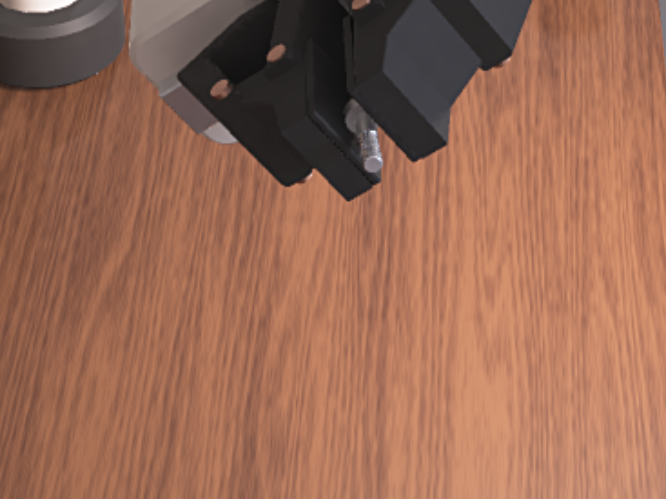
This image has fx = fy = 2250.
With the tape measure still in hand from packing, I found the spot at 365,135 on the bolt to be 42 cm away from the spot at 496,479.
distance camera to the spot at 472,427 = 88 cm
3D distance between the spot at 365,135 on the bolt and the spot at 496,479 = 42 cm
